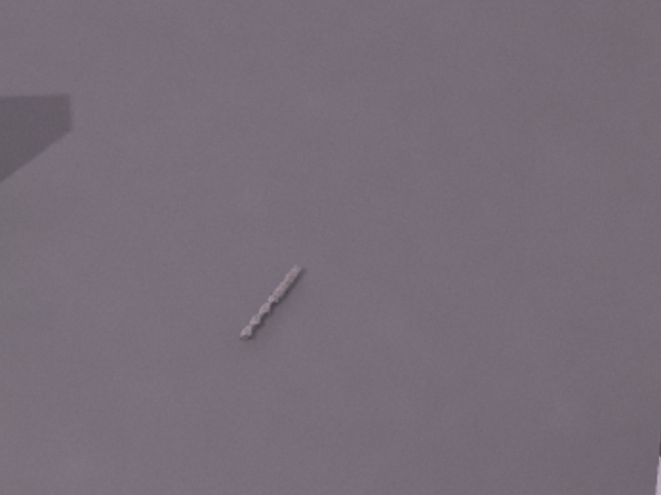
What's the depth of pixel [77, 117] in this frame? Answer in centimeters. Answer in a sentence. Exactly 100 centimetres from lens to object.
The z-distance from the camera to pixel [77, 117] is 100 centimetres.

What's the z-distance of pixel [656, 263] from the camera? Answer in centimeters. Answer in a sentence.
The range from the camera to pixel [656, 263] is 80.9 centimetres.

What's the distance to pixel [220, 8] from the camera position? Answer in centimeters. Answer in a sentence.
Measured from the camera, pixel [220, 8] is 123 centimetres away.

